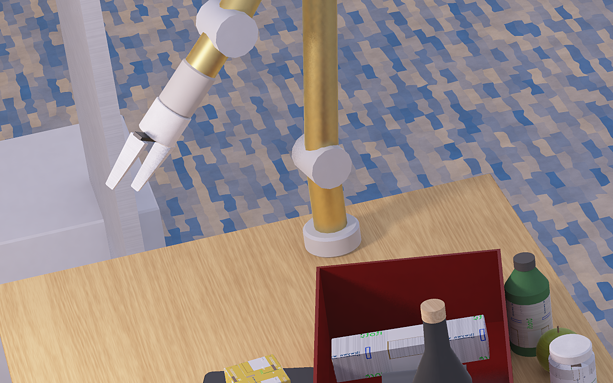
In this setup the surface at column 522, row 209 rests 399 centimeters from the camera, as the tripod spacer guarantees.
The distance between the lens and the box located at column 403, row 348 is 255 centimeters.
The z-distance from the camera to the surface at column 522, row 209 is 399 centimeters.
